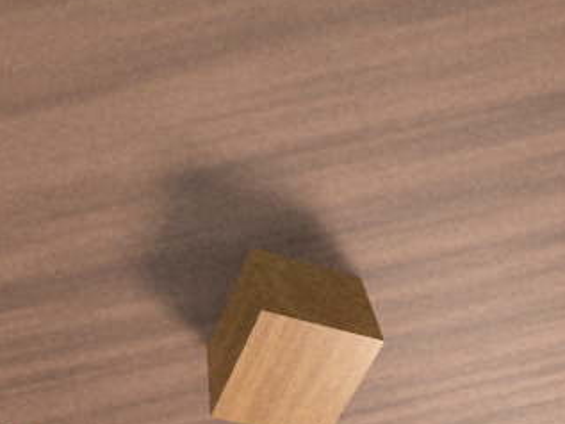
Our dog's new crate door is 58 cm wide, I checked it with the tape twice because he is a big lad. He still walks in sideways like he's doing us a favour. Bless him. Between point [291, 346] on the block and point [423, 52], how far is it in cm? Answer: ~6.4 cm.
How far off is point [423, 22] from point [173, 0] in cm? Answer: ~4.7 cm.
